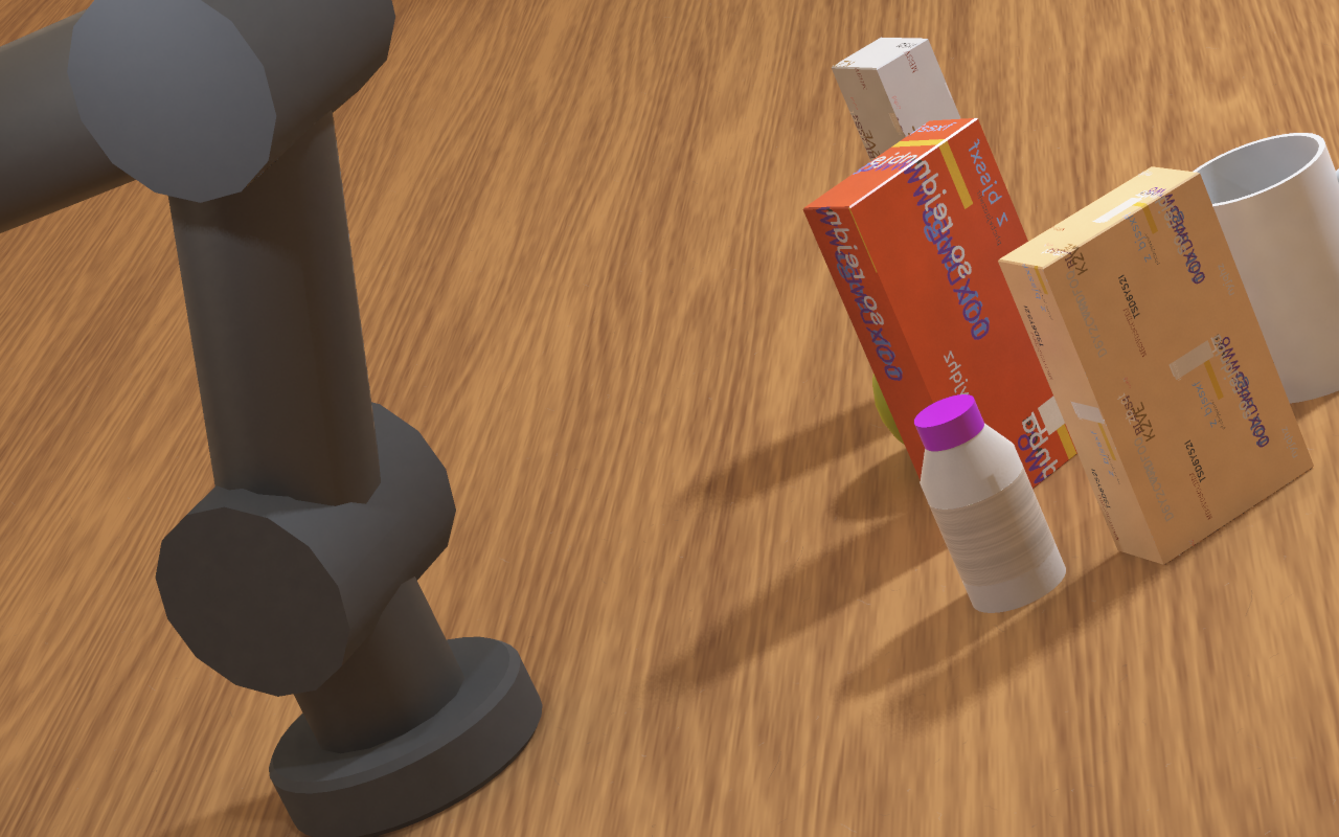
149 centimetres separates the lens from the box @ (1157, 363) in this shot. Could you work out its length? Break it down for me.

Depth = 149.0 cm (as stated)
Endpoints: (1093, 203), (1225, 523)
Apparent size = √((1225 - 1093)² + (523 - 203)²) = 346 px
Focal length ≈ 3420 px
True size = depth · apparent size / focal length = 149.0 · 346 / 3420 = 15.1 cm
